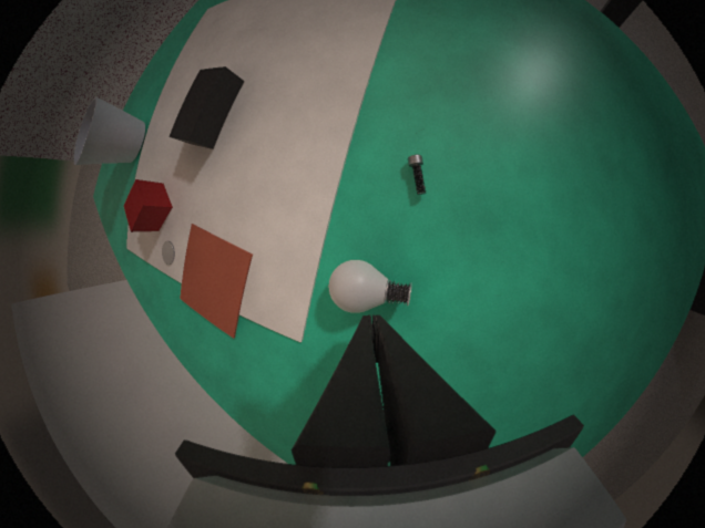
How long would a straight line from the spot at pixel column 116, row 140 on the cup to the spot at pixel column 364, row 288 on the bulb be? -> 12.8 in
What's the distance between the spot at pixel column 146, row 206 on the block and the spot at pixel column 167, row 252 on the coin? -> 2.1 in
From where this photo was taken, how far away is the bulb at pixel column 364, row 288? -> 5 in
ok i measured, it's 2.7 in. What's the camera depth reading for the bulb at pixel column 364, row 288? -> 2.7 in
